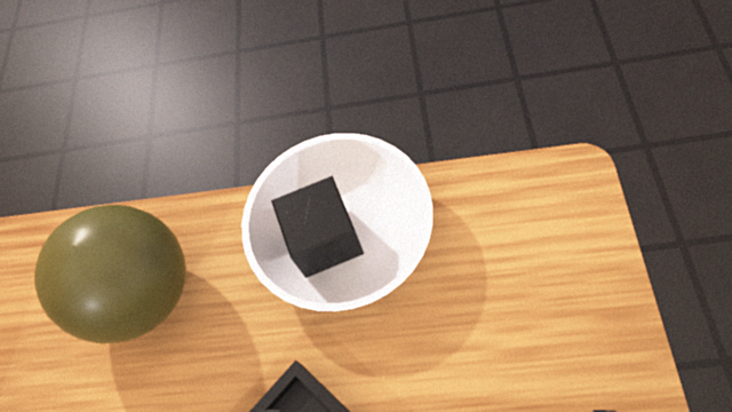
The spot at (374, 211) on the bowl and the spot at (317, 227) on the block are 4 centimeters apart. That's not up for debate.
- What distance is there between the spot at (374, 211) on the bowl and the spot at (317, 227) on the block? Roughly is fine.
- 4 centimeters
